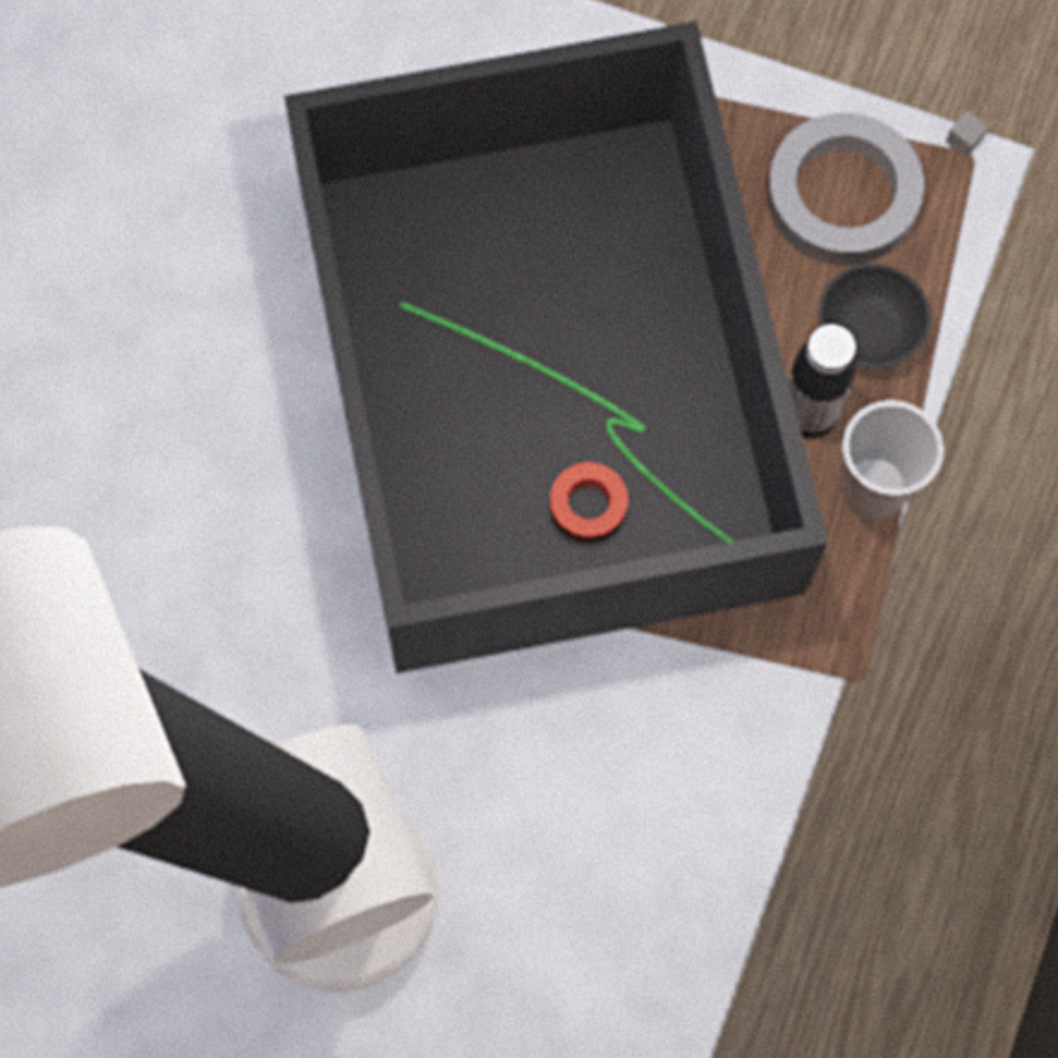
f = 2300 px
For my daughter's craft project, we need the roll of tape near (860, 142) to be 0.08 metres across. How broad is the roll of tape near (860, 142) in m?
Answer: 0.11 metres.
